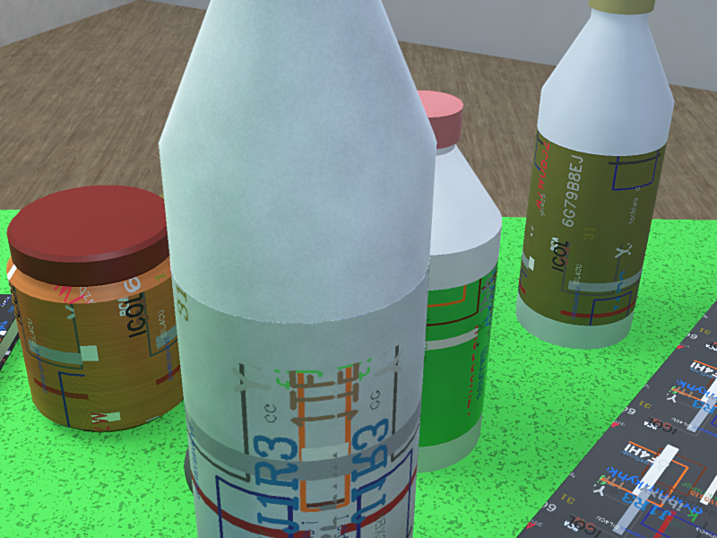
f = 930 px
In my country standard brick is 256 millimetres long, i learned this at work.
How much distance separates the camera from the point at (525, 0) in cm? 341.6
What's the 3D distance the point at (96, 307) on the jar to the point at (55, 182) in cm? 226.6
